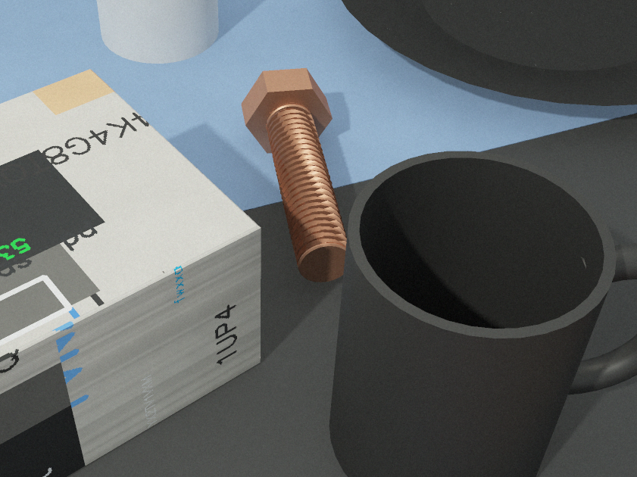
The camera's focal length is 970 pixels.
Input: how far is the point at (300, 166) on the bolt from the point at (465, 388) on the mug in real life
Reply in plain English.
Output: I'd say 14.4 centimeters.
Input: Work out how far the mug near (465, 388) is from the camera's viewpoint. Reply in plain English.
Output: That's 23.9 centimeters.
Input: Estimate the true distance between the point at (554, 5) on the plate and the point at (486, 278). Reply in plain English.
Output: Around 23.8 centimeters.
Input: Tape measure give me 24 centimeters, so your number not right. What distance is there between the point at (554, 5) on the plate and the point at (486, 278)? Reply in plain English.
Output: It comes to 24 centimeters.
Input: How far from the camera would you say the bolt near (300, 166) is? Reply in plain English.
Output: It's 36.4 centimeters away.
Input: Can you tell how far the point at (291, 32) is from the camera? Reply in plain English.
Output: That's 47.6 centimeters.
